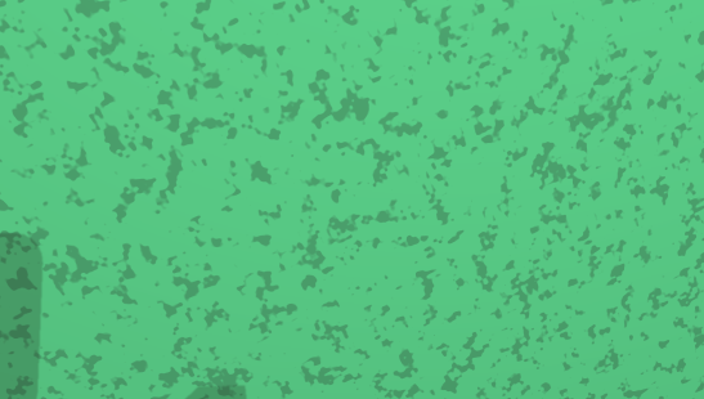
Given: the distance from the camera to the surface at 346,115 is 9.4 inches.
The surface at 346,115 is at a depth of 9.4 inches.
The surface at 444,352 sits 10.7 inches from the camera.
